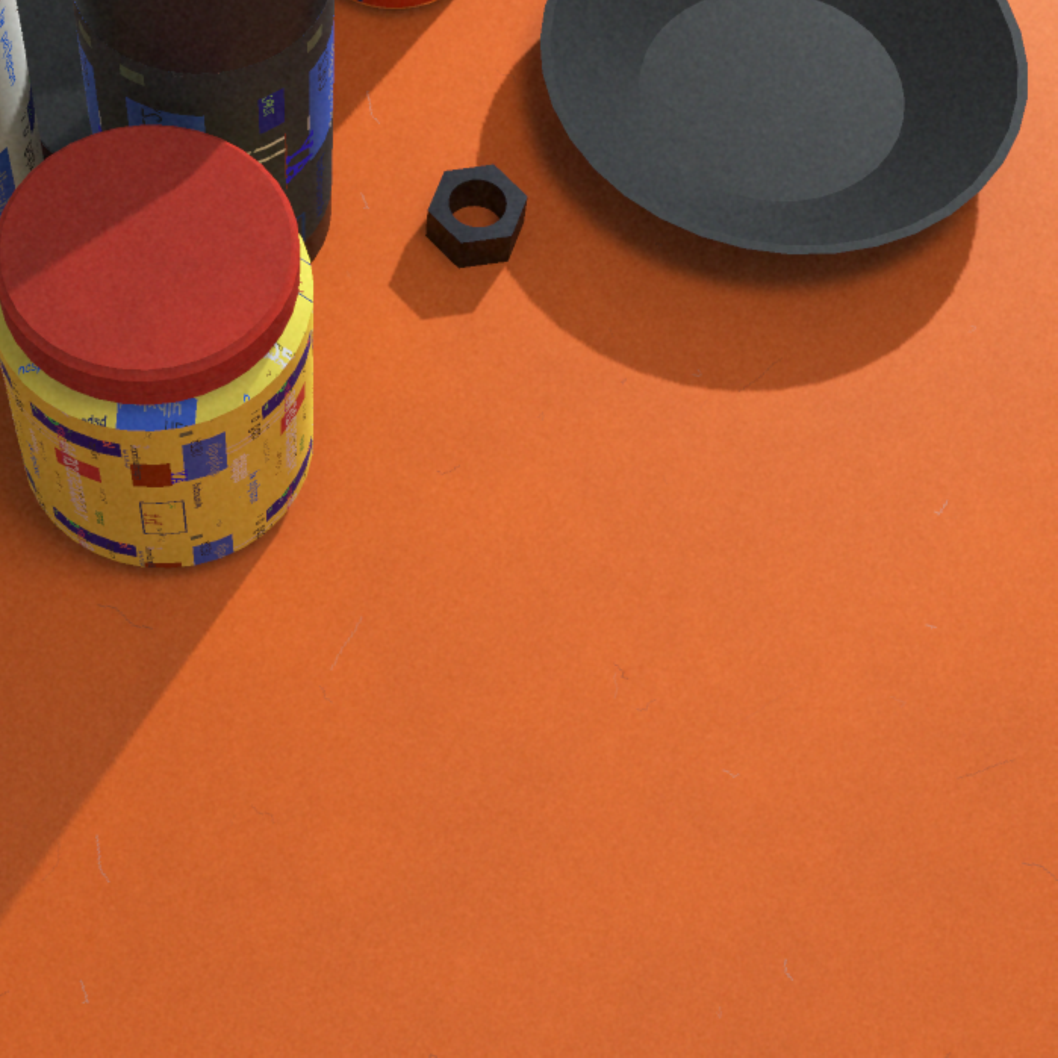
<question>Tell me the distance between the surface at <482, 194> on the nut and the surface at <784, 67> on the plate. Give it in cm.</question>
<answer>~10.6 centimetres.</answer>
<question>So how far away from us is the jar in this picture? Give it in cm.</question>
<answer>~54 centimetres.</answer>
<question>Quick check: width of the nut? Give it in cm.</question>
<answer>~2.7 centimetres.</answer>
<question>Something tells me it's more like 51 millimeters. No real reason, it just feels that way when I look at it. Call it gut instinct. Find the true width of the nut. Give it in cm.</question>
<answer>~2.7 centimetres.</answer>
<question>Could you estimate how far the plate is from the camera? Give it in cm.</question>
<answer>~69.8 centimetres.</answer>
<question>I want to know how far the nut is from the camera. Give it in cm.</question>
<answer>~67.4 centimetres.</answer>
